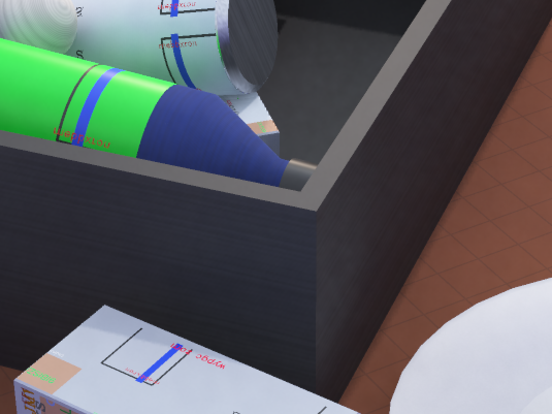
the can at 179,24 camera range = 1025 mm.
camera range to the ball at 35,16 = 1014 mm.
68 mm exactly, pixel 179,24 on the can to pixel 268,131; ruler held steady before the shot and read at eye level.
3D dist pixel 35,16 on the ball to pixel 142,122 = 98 mm.
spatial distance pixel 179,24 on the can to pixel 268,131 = 68 mm.
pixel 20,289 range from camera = 900 mm.
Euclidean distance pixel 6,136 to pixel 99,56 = 184 mm.
